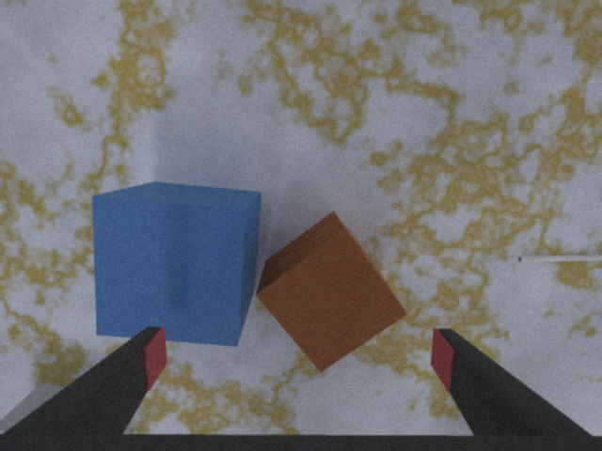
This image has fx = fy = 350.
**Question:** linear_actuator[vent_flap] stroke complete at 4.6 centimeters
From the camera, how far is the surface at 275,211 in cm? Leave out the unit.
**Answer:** 19.3

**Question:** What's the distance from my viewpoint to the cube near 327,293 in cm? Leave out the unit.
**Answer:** 15.2

